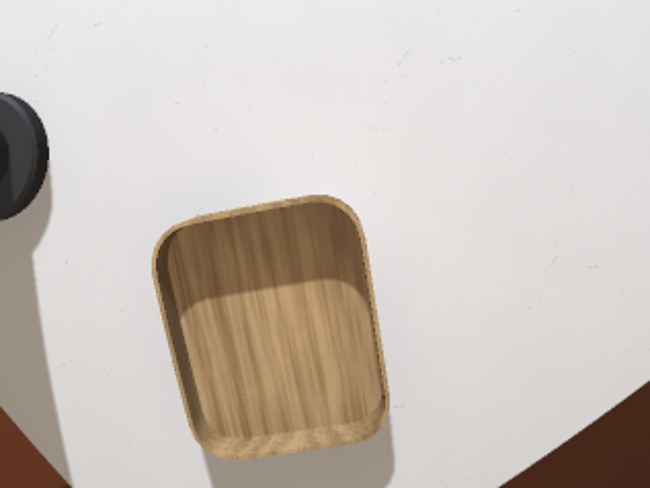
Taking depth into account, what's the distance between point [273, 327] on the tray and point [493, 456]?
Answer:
About 178 mm, straight-line.
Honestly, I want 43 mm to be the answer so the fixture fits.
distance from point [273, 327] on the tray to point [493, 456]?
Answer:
That's roughly 178 mm.
